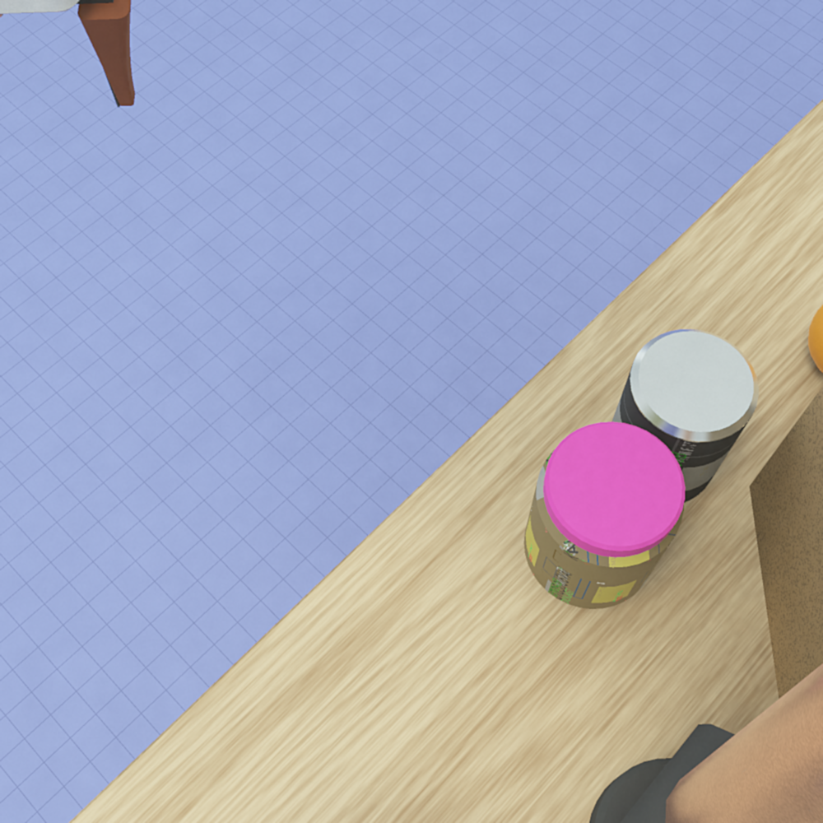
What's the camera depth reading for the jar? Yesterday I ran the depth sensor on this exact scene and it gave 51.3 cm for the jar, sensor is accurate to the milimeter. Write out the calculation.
Depth = 51.3 cm, as given
So the depth is 51.3 cm.
